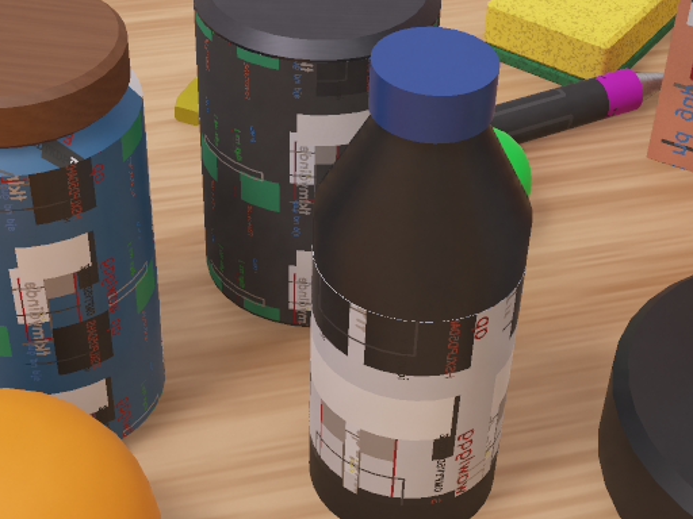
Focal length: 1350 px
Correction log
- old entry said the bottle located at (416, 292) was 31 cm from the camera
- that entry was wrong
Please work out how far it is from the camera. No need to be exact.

Roughly 32 cm

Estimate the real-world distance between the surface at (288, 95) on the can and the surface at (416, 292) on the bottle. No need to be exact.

Roughly 9 cm

